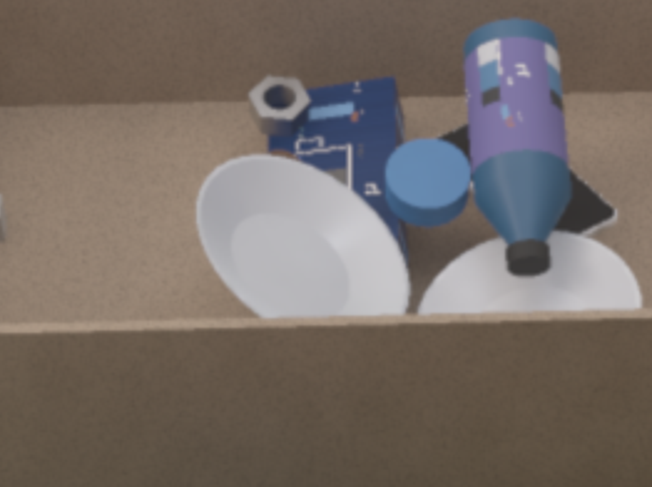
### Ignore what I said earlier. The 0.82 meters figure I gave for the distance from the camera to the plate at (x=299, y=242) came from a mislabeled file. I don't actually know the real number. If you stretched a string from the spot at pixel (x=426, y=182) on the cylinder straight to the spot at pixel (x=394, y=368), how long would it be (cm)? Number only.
22.1

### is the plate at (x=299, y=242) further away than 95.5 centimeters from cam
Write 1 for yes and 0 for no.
1

